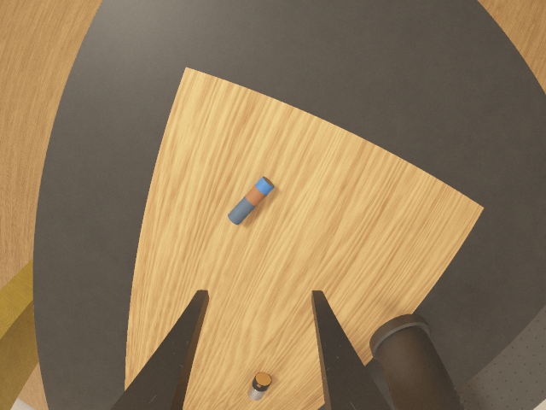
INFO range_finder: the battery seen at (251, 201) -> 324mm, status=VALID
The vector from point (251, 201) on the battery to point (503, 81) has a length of 396mm.
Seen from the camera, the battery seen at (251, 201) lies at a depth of 324mm.
